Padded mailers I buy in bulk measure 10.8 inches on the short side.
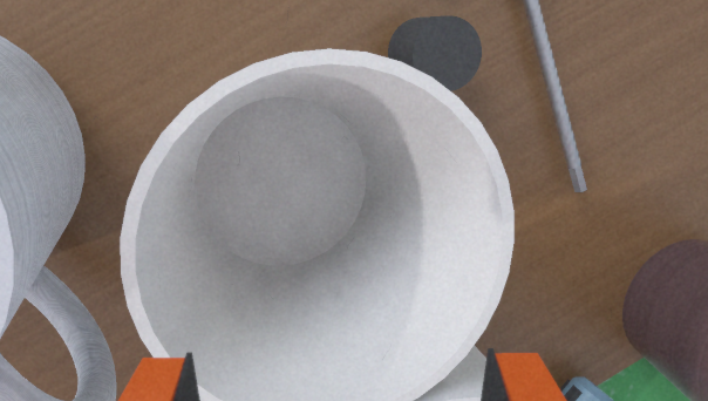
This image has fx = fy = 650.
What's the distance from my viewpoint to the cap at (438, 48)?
7.6 inches
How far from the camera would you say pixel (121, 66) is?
7.7 inches
